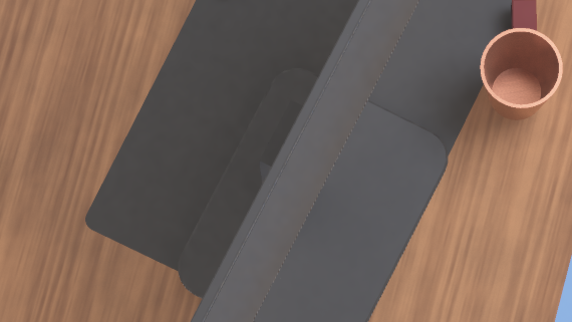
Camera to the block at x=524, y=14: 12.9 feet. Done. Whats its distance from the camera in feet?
12.9 feet
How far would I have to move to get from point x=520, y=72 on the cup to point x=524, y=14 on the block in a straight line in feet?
0.2 feet
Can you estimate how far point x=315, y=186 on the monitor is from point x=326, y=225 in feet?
0.6 feet
